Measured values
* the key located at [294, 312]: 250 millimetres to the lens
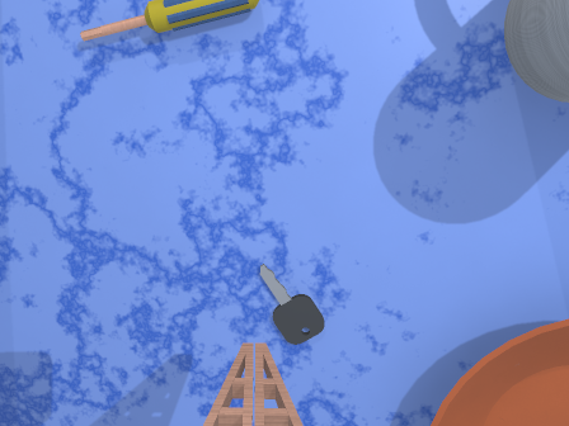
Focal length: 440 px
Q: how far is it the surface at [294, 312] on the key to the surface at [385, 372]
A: It comes to 64 millimetres.
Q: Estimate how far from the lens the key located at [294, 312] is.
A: It's 250 millimetres.
